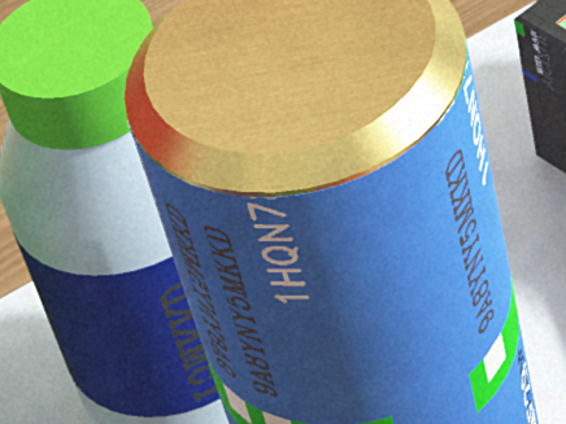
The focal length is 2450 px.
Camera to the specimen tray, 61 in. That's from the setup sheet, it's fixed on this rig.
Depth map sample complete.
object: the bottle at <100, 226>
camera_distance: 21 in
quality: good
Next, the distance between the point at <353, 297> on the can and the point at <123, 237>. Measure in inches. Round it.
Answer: Approximately 4 in
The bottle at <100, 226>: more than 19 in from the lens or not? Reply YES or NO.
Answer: YES
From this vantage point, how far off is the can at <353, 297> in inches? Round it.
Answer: Approximately 17 in
